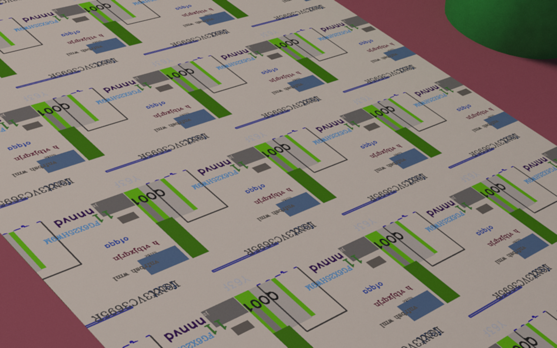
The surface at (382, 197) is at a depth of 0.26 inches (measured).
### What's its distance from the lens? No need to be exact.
0.26 inches can't be right. It looks like about 14 inches.

